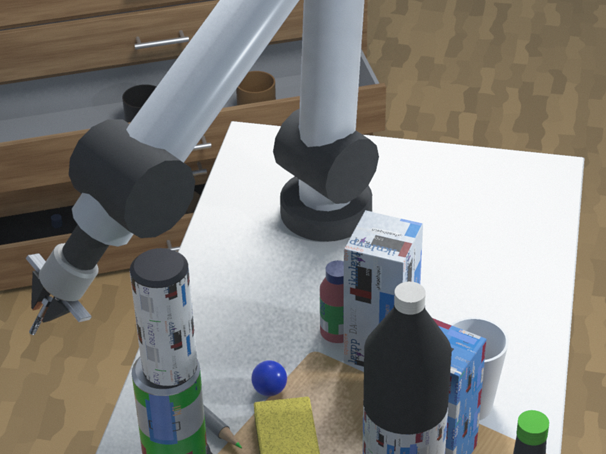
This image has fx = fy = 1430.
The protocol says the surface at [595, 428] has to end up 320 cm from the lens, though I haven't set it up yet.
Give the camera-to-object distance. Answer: Approx. 263 cm
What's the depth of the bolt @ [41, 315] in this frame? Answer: Approx. 167 cm
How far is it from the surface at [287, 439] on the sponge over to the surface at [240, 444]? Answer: Approx. 6 cm
